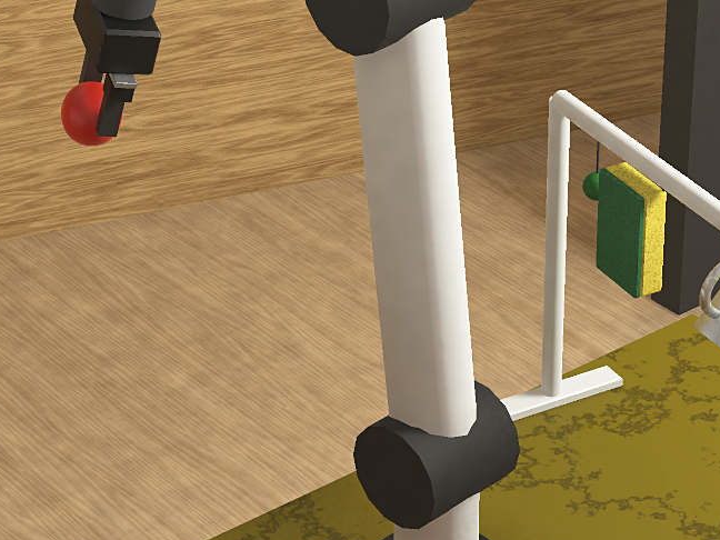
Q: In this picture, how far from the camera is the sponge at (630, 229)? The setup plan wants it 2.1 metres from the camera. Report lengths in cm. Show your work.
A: True size ≈ 11.9 cm
Endpoints: (627, 292), (633, 168)
Apparent size = √((633 - 627)² + (292 - 168)²) = 124 px
Focal length ≈ 2540 px
Distance = focal length × true size / apparent size = 2540 × 11.9 / 124 = 243.8 cm
